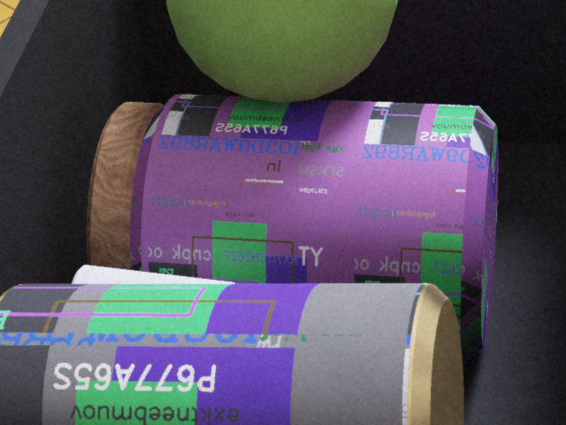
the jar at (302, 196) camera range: 20.1 inches
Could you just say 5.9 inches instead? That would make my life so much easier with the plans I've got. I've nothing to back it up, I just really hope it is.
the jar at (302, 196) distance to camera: 20.1 inches
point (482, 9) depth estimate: 24.1 inches
